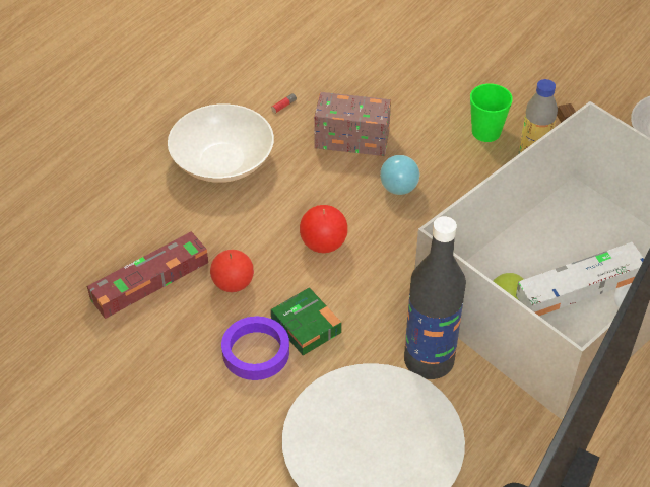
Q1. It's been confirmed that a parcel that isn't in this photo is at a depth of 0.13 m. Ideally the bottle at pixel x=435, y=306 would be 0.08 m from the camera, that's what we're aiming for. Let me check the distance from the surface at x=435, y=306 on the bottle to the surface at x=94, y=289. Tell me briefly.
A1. approx 0.54 m

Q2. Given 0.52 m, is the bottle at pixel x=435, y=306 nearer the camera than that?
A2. Nope

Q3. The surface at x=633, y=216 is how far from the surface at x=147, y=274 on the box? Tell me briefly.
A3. Approximately 0.8 m.

